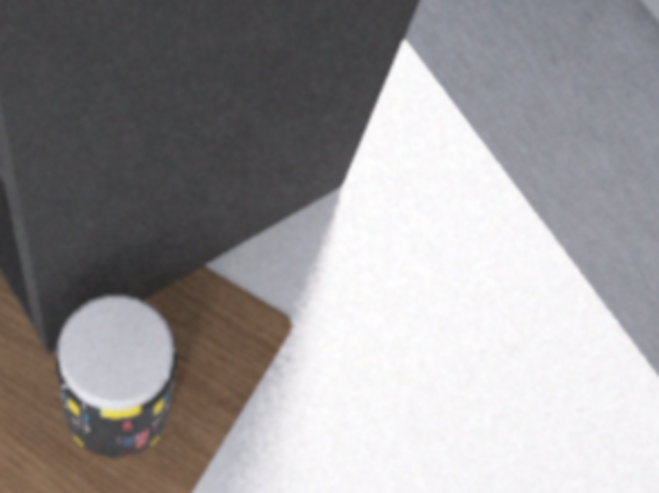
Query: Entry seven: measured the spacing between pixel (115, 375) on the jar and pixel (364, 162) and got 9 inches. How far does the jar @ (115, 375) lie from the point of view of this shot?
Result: 20 inches
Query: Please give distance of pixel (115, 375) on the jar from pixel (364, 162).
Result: 9 inches
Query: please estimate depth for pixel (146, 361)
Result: 20 inches
